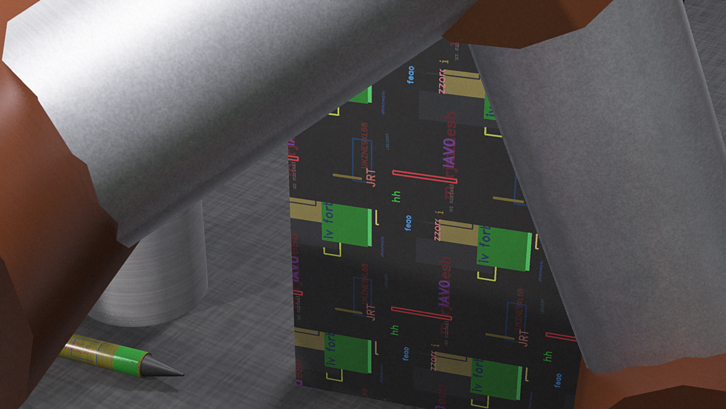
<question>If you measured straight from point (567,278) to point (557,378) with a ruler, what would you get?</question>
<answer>Roughly 7.1 inches</answer>
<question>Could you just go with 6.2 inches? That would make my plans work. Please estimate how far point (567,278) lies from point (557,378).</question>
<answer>Roughly 7.1 inches</answer>
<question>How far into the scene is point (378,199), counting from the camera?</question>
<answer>Roughly 27.2 inches</answer>
